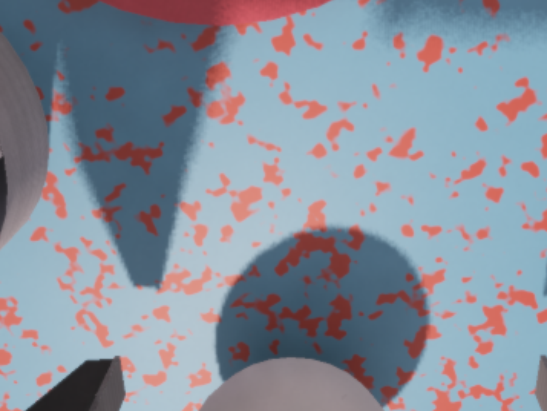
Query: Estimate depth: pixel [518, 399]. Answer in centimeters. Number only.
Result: 13
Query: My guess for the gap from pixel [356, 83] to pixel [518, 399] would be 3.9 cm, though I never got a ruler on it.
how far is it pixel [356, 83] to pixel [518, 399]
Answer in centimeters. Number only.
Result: 7.5
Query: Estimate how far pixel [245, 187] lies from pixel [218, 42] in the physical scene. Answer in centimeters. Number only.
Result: 2.6
